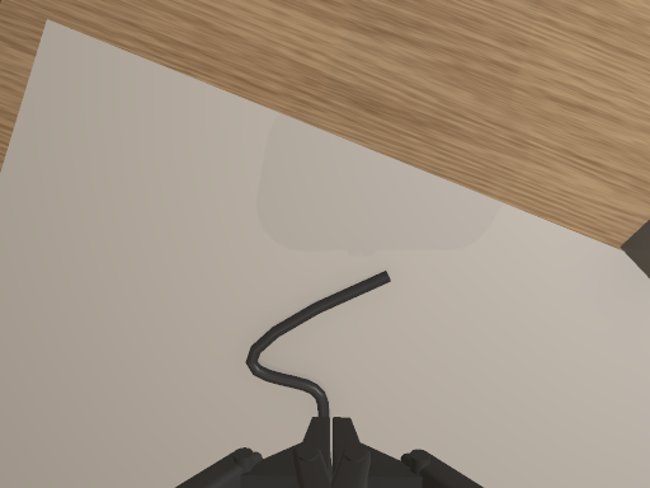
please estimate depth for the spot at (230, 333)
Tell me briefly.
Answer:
Approximately 244 millimetres.
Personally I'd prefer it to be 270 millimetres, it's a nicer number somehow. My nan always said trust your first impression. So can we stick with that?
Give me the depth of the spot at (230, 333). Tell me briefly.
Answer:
That's 244 millimetres.
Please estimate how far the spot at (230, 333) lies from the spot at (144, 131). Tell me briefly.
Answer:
Around 114 millimetres, point to point.
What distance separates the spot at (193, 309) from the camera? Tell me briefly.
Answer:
Around 243 millimetres.
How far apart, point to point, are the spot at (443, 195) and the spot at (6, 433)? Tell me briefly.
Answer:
Just about 272 millimetres.
